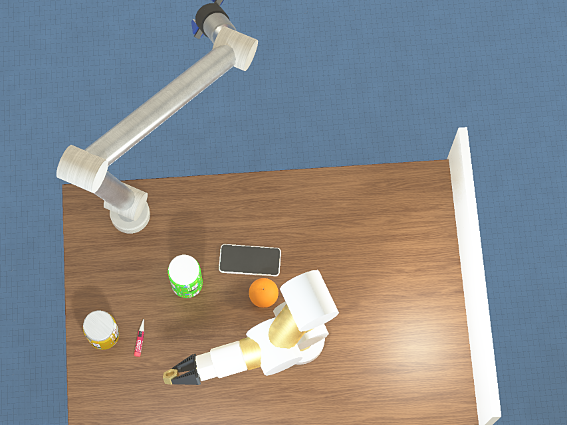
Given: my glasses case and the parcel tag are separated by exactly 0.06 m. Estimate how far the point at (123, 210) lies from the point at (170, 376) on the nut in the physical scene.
around 0.44 m
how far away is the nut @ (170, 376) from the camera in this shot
around 3 m
